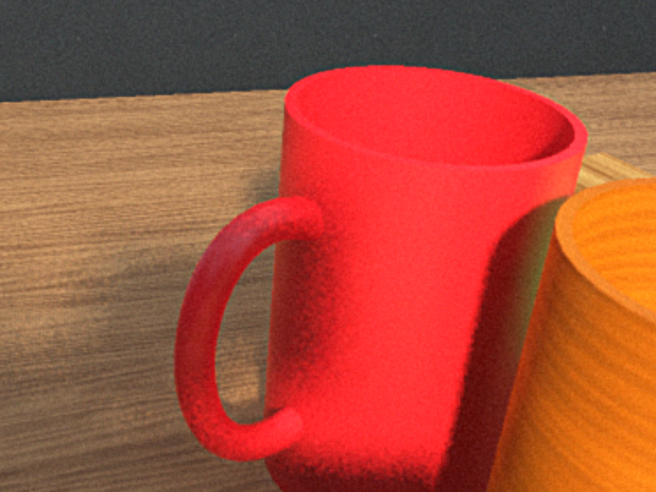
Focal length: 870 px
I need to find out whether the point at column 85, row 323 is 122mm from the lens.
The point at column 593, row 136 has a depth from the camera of 560mm.
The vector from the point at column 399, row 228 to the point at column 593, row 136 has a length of 398mm.
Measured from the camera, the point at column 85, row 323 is 322mm away.
